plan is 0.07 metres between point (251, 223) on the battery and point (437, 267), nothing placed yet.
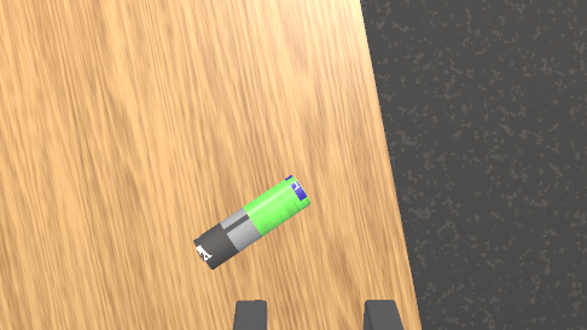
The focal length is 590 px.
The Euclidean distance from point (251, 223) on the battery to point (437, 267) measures 0.13 metres.
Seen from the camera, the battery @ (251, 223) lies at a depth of 0.34 metres.
